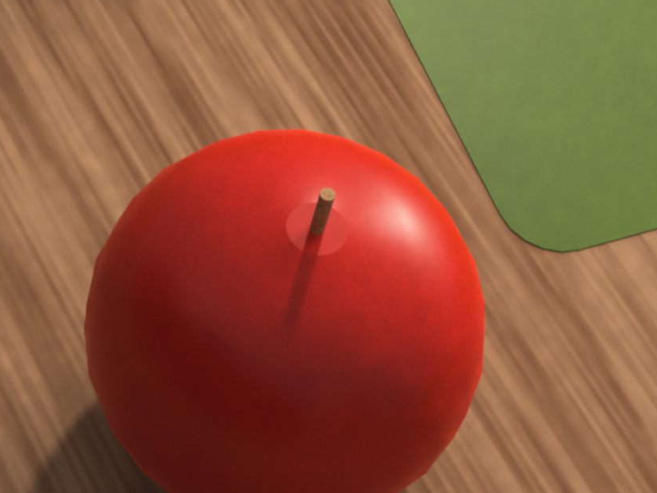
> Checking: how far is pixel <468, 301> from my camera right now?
28.5 cm
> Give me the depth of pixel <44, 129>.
35.5 cm
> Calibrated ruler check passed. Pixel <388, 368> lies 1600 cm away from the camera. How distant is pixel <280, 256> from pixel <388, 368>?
2.5 cm
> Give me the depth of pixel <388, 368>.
It looks closer to 27 cm, so I'd double-check that 1600 cm.
